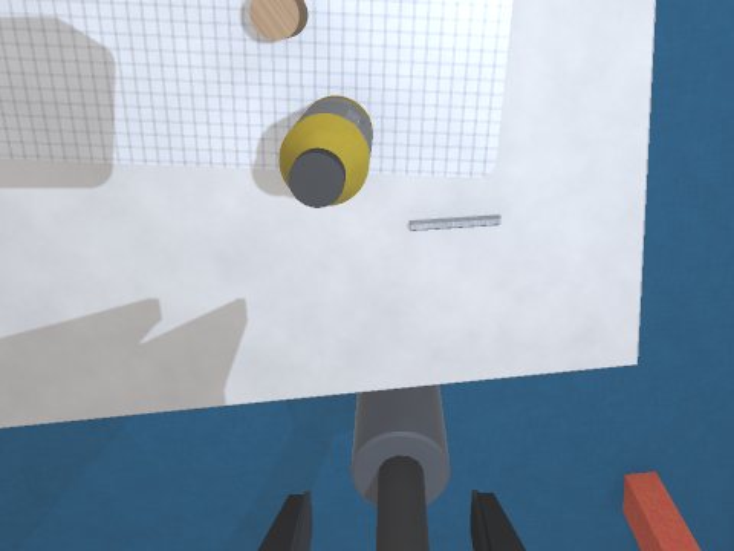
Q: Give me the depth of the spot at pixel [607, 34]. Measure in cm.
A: ~43.3 centimetres
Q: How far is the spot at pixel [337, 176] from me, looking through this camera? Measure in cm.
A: ~33.5 centimetres
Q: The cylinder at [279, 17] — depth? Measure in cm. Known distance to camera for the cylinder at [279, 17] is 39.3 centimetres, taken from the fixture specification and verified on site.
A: 39.3 centimetres
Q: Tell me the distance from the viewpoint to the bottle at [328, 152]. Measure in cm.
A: ~33.8 centimetres
